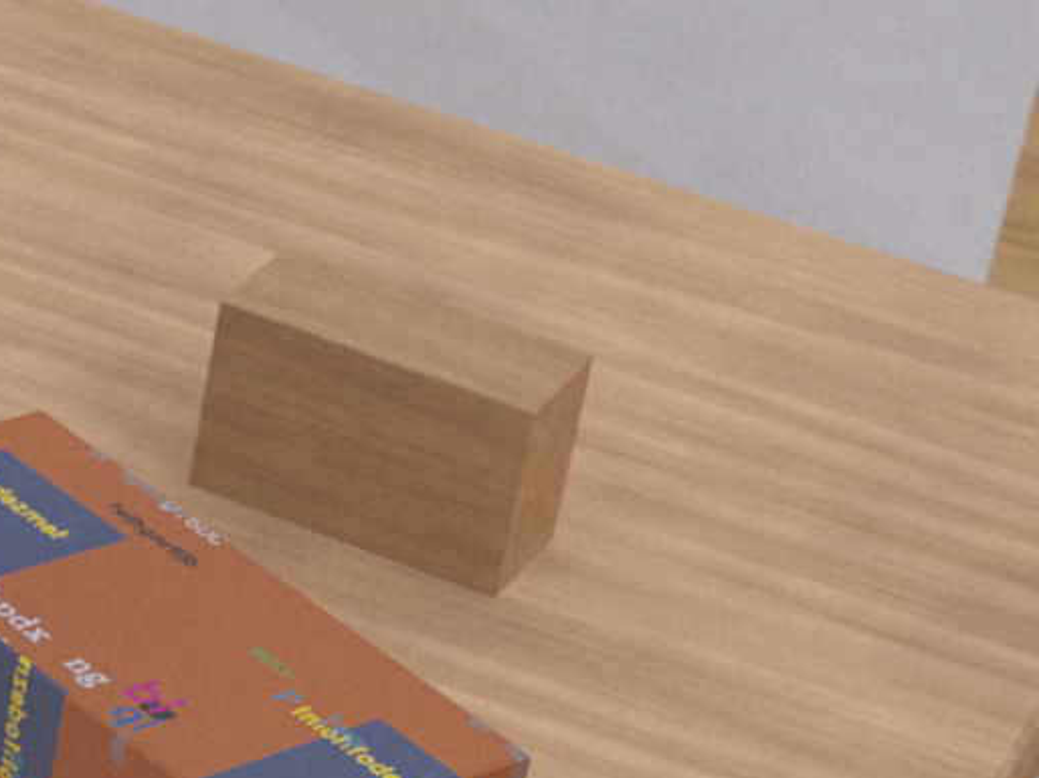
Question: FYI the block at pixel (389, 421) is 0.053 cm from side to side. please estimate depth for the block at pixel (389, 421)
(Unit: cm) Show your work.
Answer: 0.053 cm can't be right, so I'll go by the picture.
True size ≈ 5.3 cm
Edge pixels: (344, 540), (428, 300)
Apparent size = √((428 - 344)² + (540 - 300)²) = 254 px
Focal length ≈ 5120 px
Depth = focal length · true size / apparent size = 5120 · 5.3 / 254 = 106.8 cm
